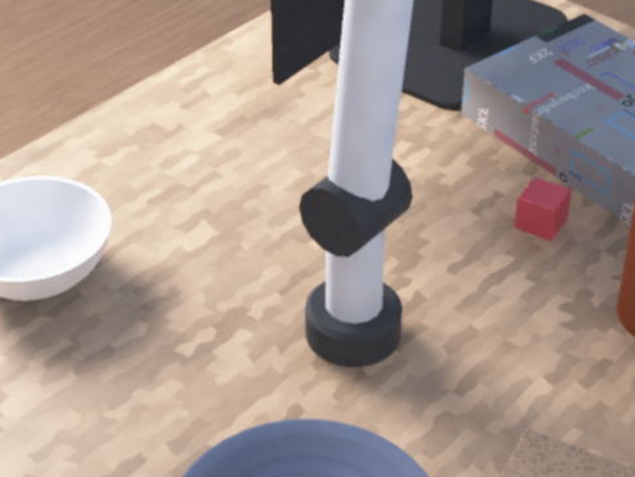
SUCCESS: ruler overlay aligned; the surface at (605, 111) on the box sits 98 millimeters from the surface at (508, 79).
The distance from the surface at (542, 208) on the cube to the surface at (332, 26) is 252 millimeters.
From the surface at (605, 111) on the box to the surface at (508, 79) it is 98 millimeters.
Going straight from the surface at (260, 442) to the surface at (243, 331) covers 135 millimeters.
